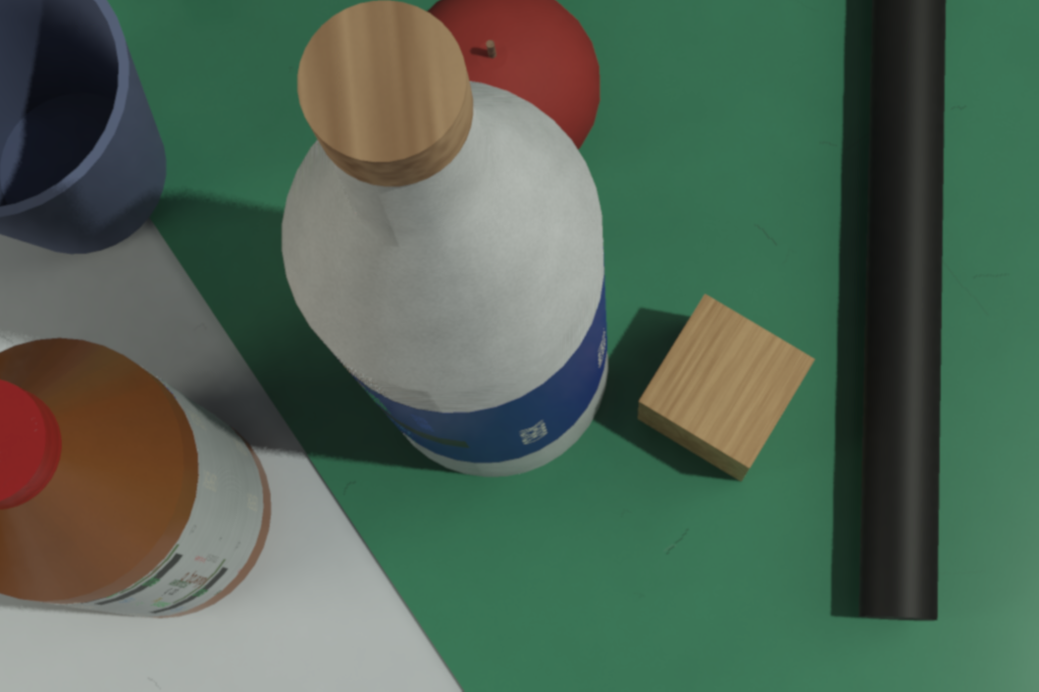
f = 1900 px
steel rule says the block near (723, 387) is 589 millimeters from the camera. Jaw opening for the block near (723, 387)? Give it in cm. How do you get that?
Distance = 58.9 cm (your figure)
Edges: (668, 355), (777, 420)
Size in pixels = √((777 − 668)² + (420 − 355)²) = 127 px
Physical size = distance × size in pixels ÷ focal length = 58.9 × 127 ÷ 1900 = 3.9 cm
